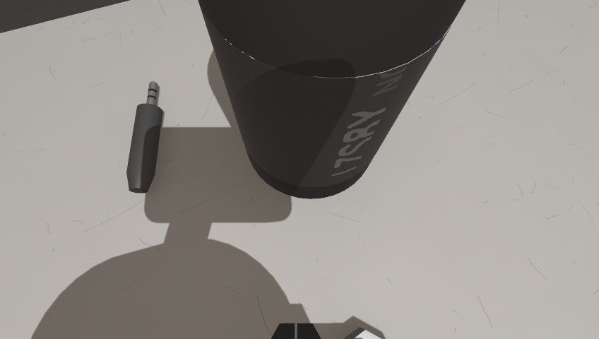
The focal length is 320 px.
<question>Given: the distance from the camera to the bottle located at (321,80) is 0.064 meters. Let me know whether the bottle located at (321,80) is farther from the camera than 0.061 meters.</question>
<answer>Yes</answer>
